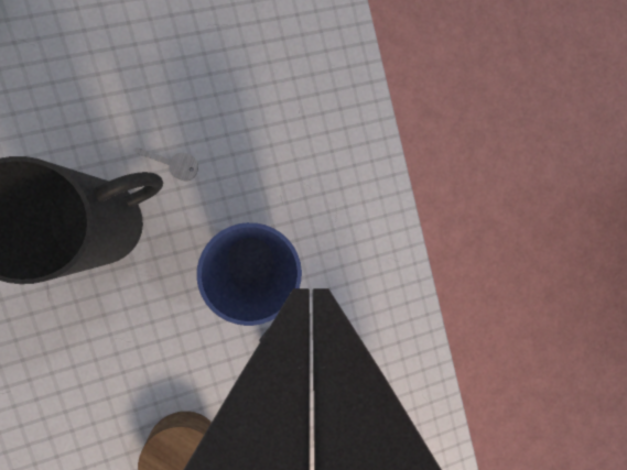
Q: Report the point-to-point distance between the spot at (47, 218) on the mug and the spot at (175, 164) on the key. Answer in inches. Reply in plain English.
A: Straight line: 4 in.
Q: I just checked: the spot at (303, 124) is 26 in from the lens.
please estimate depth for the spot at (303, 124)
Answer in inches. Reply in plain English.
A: The answer is 26 in.
